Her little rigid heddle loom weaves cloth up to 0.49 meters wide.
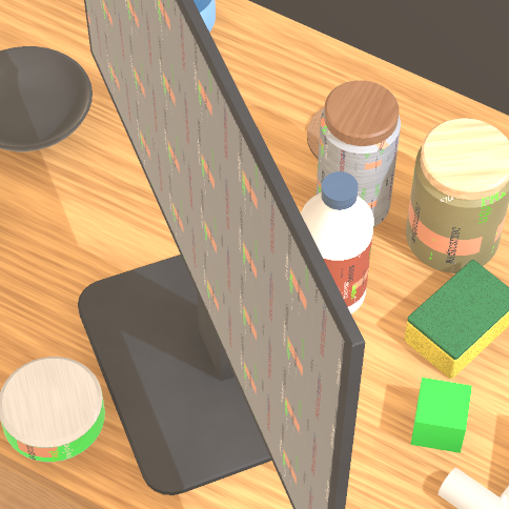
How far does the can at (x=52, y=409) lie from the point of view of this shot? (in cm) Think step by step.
Physical size ≈ 8.3 cm
Endpoints: (1, 423), (101, 395)
Size in pixels = √((101 - 1)² + (423 - 395)²) = 104 px
Focal length ≈ 1510 px
Depth = focal length × physical size / size in pixels = 1510 × 8.3 / 104 = 120.5 cm
